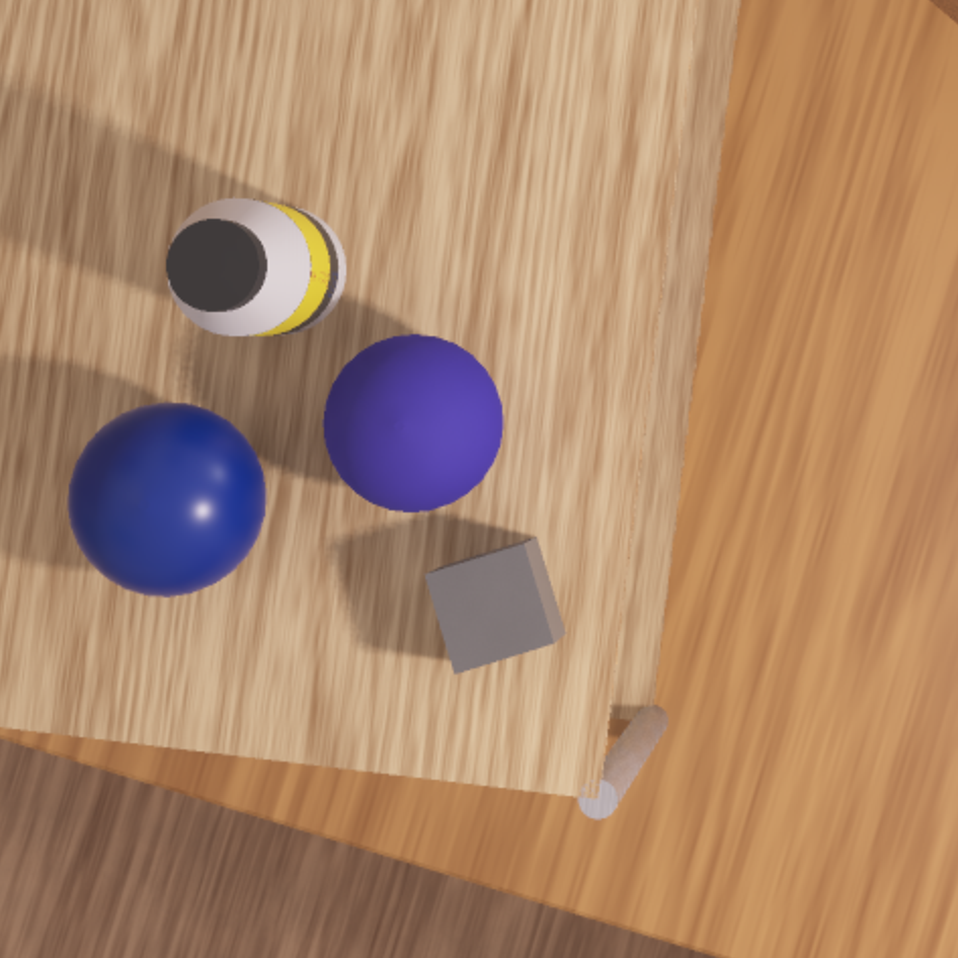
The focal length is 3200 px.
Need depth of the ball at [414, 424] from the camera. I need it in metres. 1.075
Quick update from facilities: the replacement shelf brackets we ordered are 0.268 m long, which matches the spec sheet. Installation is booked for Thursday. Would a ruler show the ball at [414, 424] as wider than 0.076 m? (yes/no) no
